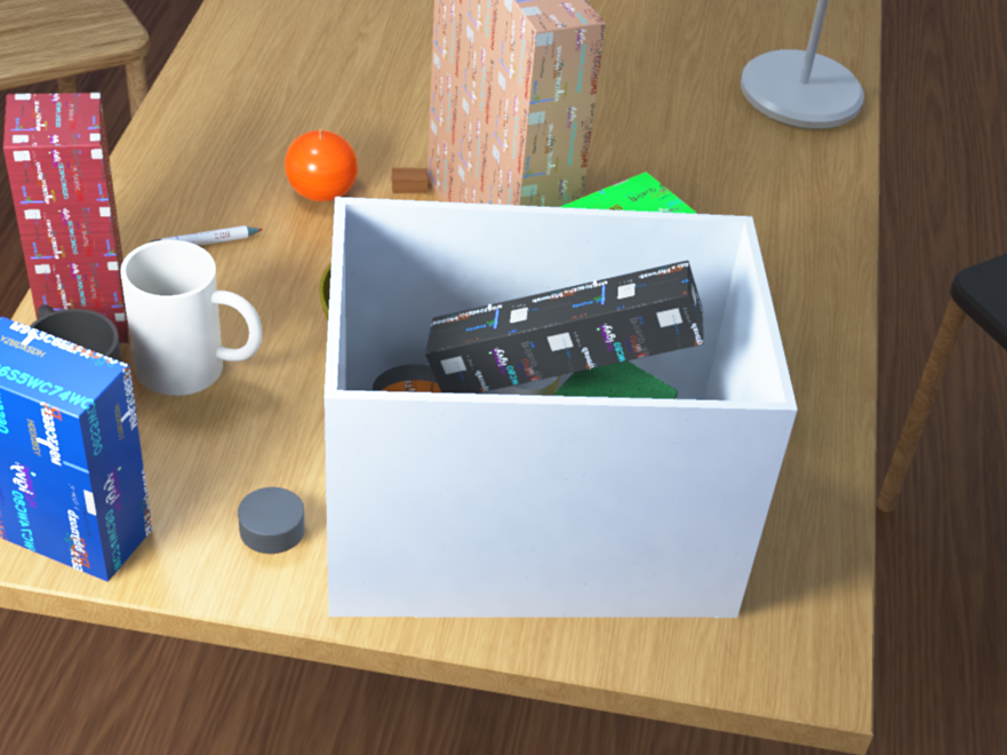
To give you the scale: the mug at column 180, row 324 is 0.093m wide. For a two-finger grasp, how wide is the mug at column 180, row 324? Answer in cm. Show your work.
True size = 9.3 cm (from the question)
Answer: 9.3 cm
